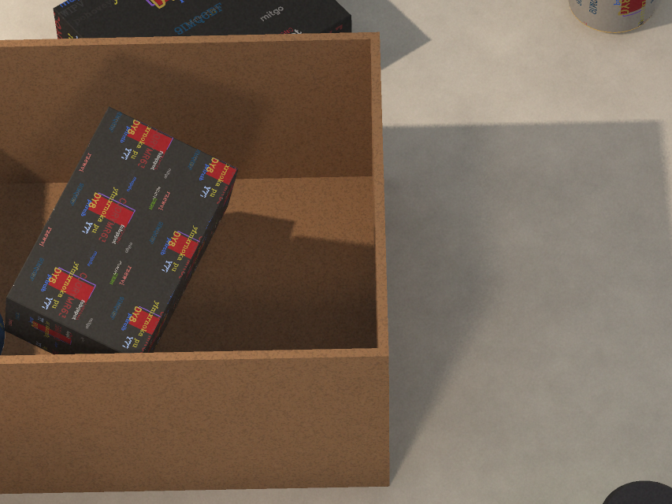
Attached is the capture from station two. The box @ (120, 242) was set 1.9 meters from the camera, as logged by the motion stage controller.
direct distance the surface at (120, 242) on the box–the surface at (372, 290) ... 0.27 meters.
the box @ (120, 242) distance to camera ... 1.9 meters.
